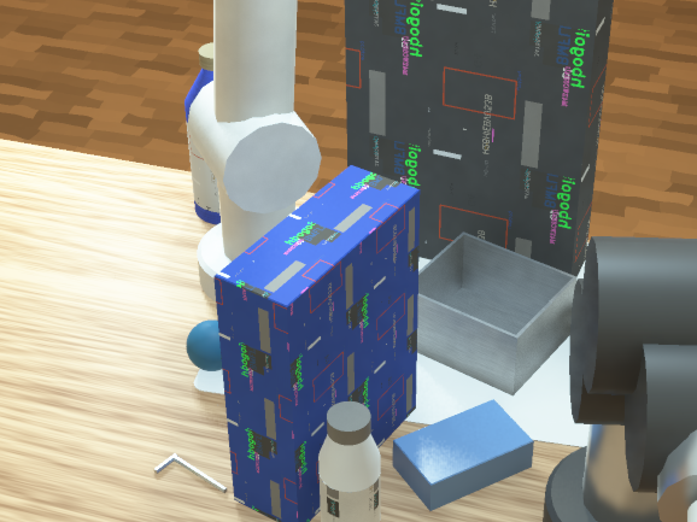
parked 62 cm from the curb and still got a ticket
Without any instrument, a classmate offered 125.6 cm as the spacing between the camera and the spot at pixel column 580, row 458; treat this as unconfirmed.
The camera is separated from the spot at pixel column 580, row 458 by 105.5 cm.
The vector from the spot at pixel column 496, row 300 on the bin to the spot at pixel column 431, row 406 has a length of 14.6 cm.
